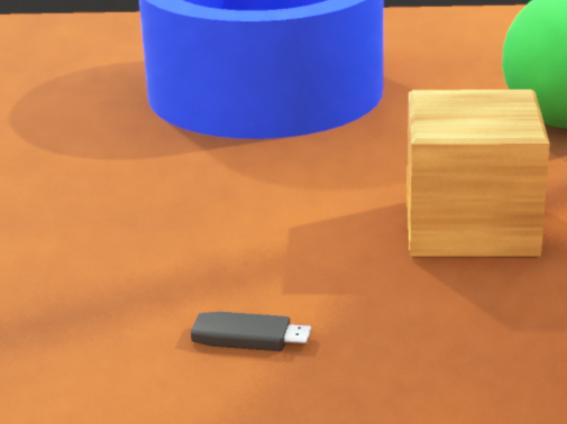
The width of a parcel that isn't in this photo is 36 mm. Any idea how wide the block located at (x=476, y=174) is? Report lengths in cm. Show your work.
Distance from the camera ≈ 42.0 cm
Edge pixels: (408, 173), (547, 173)
Apparent size = 547 - 408 = 139 px
Focal length ≈ 1330 px
Actual size = distance from the camera * apparent size / focal length = 42.0 * 139 / 1330 = 4.4 cm
